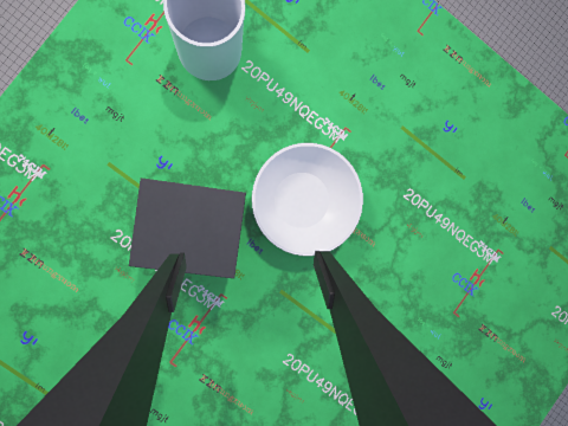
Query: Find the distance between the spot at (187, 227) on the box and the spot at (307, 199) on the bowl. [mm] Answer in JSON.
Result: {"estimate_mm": 164}
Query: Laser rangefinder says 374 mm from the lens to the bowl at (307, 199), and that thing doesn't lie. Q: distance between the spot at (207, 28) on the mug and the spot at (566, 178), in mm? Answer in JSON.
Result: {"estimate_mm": 501}
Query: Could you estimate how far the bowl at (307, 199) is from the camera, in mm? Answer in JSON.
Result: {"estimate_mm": 374}
